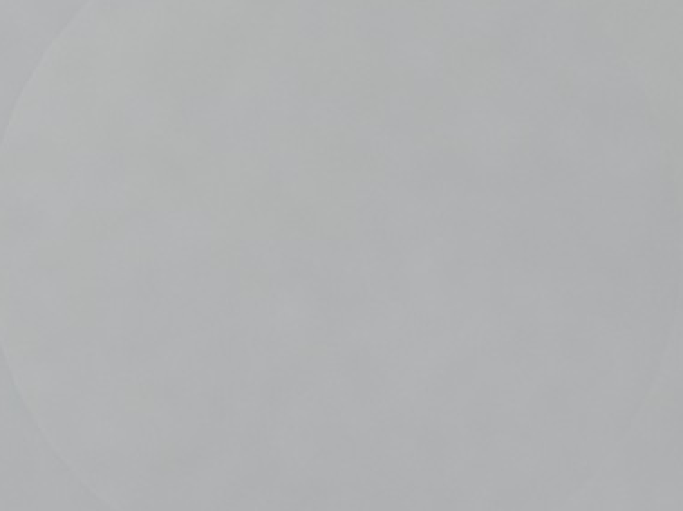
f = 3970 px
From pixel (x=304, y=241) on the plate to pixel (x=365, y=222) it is 1.1 cm.
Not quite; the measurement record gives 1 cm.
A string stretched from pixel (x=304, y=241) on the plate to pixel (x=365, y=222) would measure 1 cm.
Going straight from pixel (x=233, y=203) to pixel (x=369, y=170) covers 2.2 cm.
